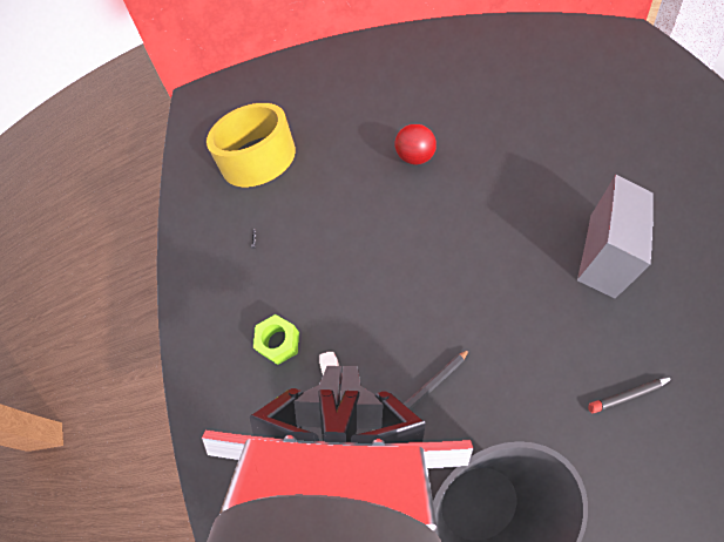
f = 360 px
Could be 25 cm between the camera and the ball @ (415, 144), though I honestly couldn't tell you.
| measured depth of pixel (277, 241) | 34.1 cm |
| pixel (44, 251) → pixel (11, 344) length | 62.5 cm |
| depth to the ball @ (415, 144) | 33.8 cm |
